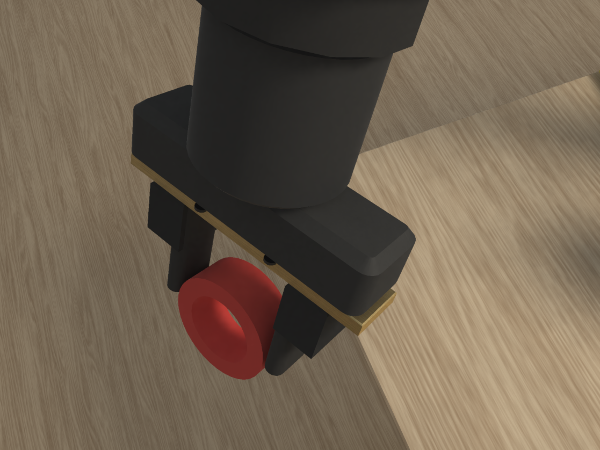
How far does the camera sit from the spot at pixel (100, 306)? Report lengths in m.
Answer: The camera is 1.407 metres from the spot at pixel (100, 306).
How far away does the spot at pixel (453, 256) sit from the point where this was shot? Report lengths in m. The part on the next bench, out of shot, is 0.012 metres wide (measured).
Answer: 0.574 metres or so.
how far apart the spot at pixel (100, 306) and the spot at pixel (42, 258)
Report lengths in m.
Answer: Close to 0.204 metres.
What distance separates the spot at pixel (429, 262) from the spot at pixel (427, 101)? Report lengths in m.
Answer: About 1.193 metres apart.
